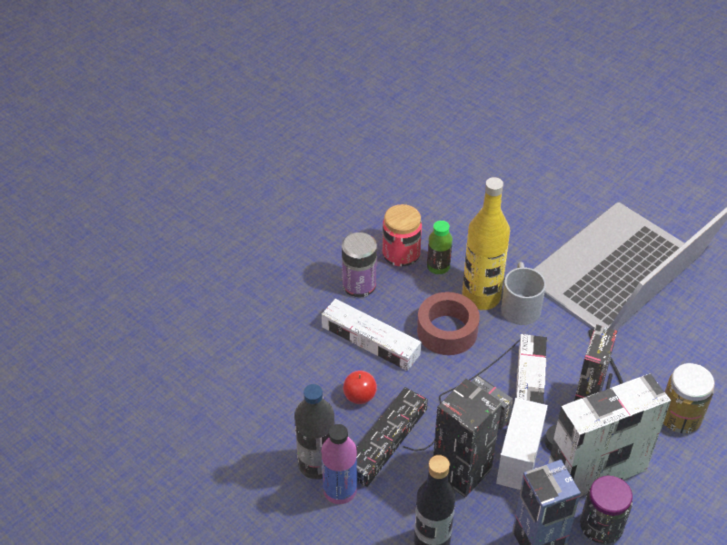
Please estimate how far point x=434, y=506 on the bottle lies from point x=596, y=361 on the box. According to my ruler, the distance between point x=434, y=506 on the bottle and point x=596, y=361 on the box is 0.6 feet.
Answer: Straight line: 0.6 feet.
